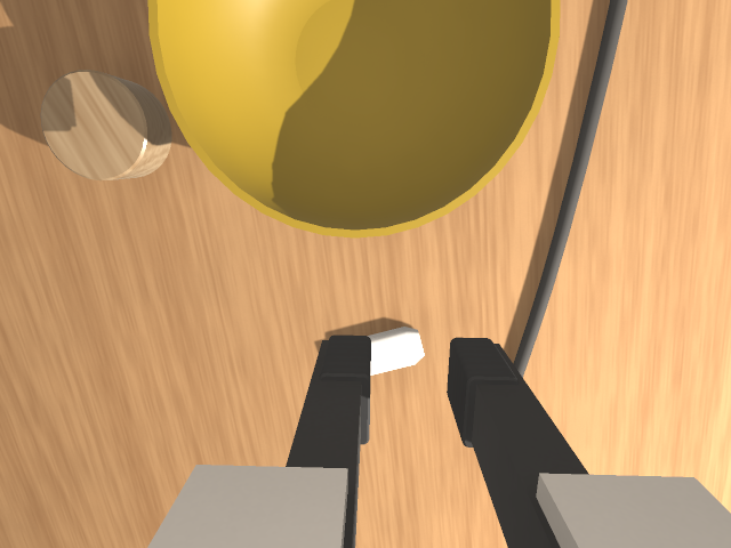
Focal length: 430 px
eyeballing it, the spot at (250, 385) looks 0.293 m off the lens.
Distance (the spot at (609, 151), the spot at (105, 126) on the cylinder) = 0.218 m
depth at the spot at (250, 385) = 0.232 m
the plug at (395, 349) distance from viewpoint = 0.216 m
